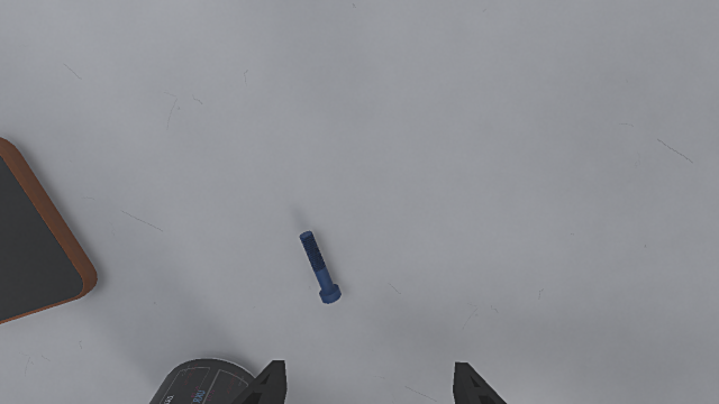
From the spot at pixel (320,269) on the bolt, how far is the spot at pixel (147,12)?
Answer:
approx. 4.7 in
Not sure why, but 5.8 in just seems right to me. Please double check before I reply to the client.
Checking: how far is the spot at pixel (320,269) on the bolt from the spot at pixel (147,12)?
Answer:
approx. 4.7 in
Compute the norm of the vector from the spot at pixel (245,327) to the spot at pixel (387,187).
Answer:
approx. 3.8 in
